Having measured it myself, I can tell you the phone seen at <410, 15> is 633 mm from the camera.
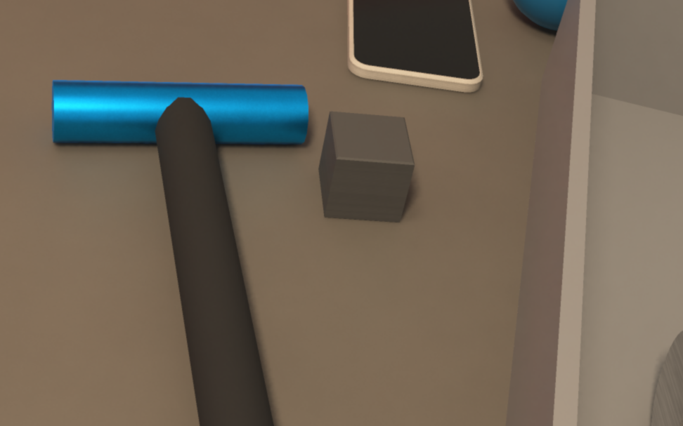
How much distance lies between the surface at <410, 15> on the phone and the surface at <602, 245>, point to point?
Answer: 175 mm
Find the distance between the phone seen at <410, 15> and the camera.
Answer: 633 mm
